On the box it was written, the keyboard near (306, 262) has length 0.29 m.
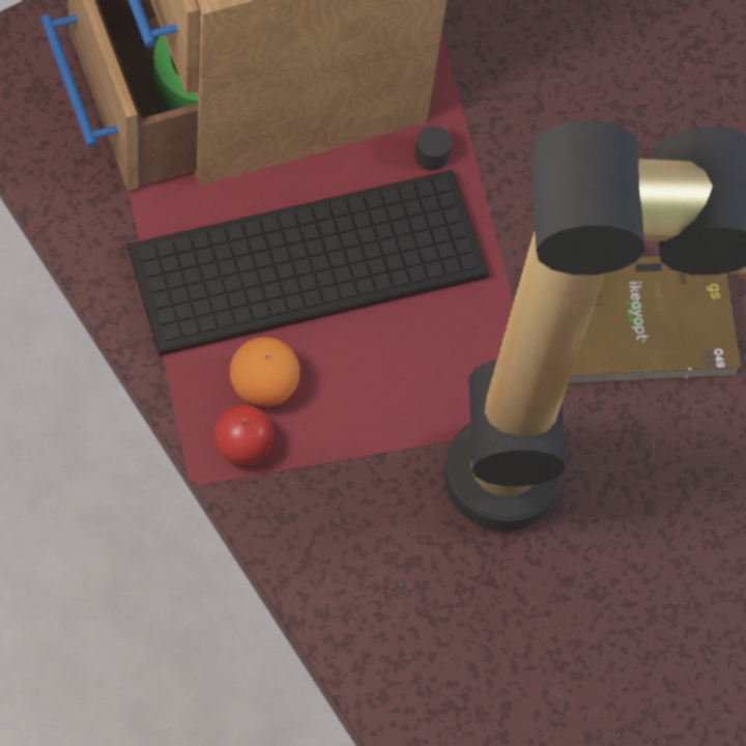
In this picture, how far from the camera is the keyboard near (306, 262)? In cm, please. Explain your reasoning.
Actual size = 29.0 cm (given)
Edges: (143, 300), (470, 222)
Apparent size = sqrt((470 - 143)^2 + (300 - 222)^2) = 336 px
Focal length ≈ 2920 px
Distance from the camera = focal length * actual size / apparent size = 2920 * 29.0 / 336 = 252.0 cm
